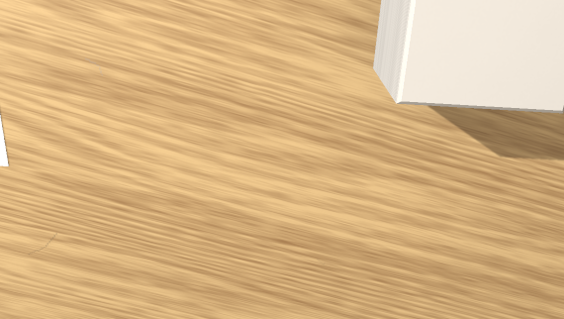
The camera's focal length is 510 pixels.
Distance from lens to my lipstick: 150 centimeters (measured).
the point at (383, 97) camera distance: 16.9 centimeters
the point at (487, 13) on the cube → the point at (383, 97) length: 5.5 centimeters
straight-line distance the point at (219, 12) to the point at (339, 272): 10.5 centimeters
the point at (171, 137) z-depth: 17.6 centimeters
